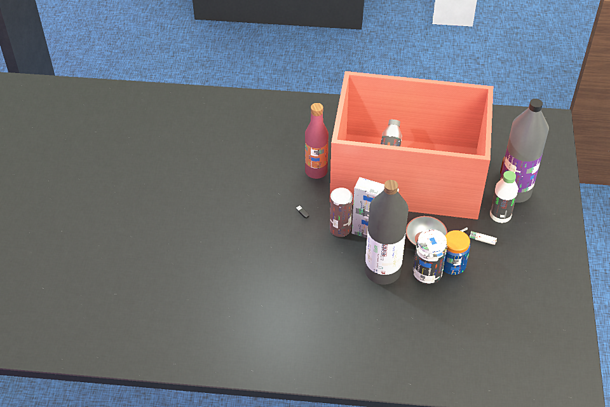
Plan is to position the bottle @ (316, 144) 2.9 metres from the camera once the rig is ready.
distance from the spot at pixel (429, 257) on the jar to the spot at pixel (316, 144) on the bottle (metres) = 0.43
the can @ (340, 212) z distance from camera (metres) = 2.36
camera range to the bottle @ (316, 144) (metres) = 2.47
